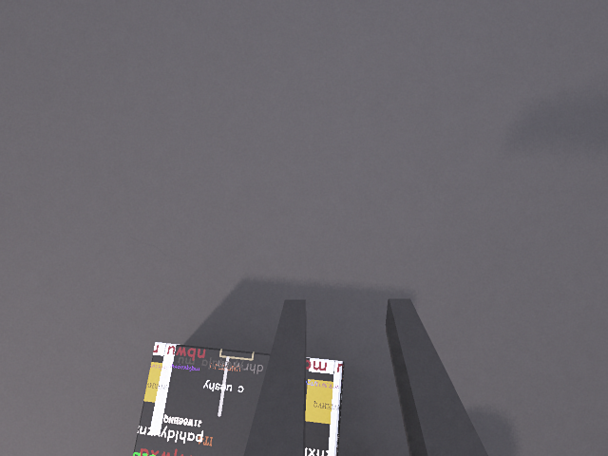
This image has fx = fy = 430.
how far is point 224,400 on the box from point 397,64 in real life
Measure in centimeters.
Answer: about 21.7 cm
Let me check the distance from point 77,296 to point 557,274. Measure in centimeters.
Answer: about 26.1 cm
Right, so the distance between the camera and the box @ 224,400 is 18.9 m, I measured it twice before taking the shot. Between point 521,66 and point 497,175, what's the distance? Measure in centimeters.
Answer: about 7.5 cm
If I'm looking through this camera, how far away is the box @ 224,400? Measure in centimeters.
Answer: It looks closer to 18.9 cm, so I'd double-check that 18.9 m.
